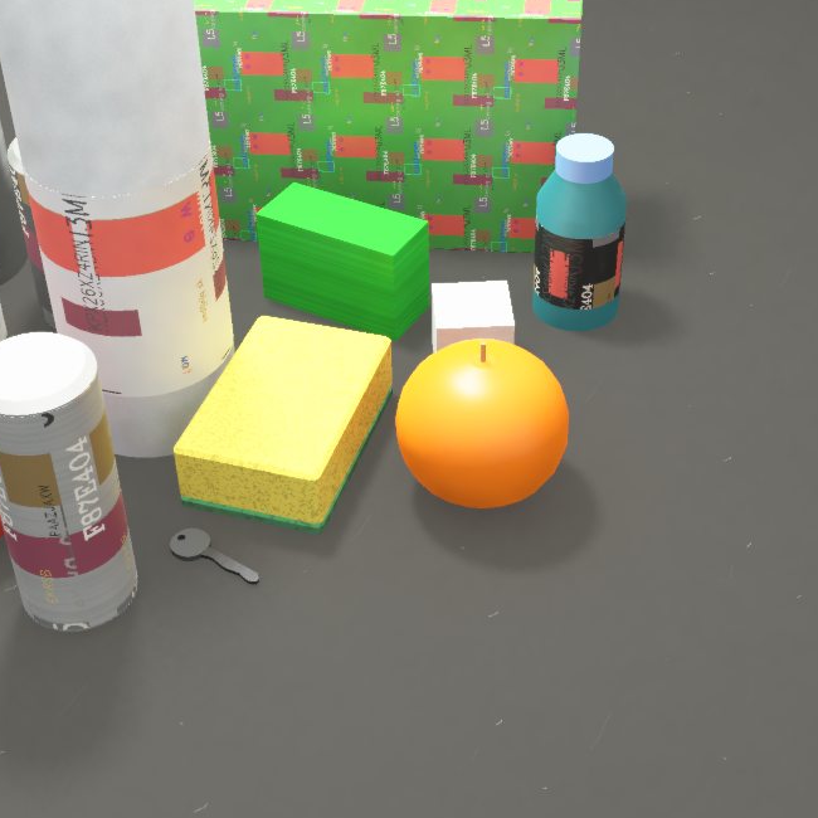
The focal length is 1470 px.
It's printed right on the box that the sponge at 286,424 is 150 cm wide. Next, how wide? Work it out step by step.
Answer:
150 cm can't be right, so I'll go by the picture.
Distance ≈ 73.0 cm
Edges: (214, 386), (359, 458)
Apparent size = √((359 - 214)² + (458 - 386)²) = 162 px
Actual size = distance × apparent size / focal length = 73.0 × 162 / 1470 = 8.0 cm
